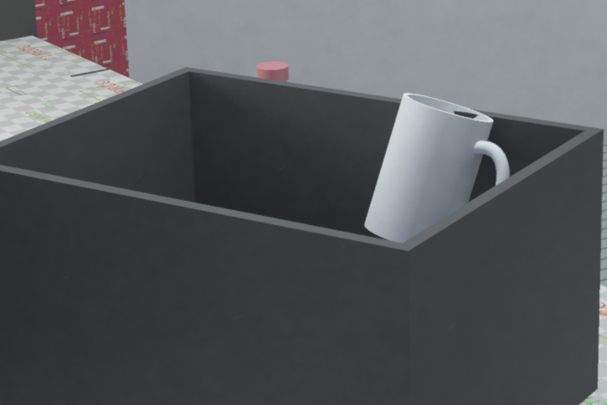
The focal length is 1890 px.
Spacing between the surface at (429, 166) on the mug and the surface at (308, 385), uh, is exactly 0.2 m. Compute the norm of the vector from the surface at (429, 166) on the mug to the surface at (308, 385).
From the surface at (429, 166) on the mug to the surface at (308, 385) it is 0.2 m.
